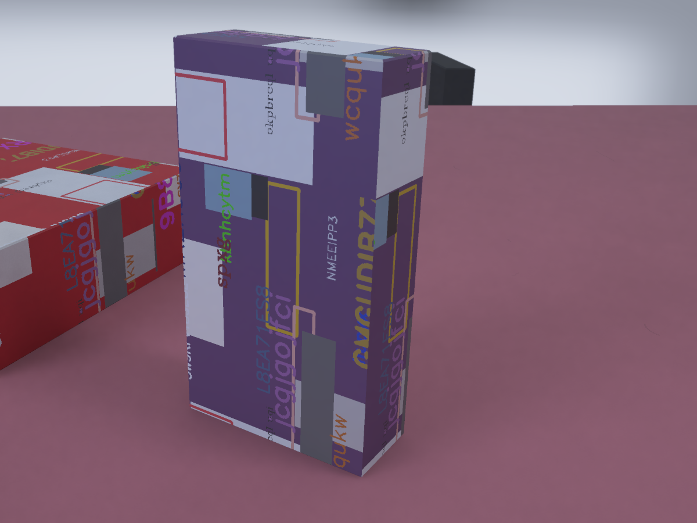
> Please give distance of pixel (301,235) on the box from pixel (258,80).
2.4 in.
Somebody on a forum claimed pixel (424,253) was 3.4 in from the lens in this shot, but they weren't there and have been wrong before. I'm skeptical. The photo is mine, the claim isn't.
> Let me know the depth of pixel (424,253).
22.2 in.
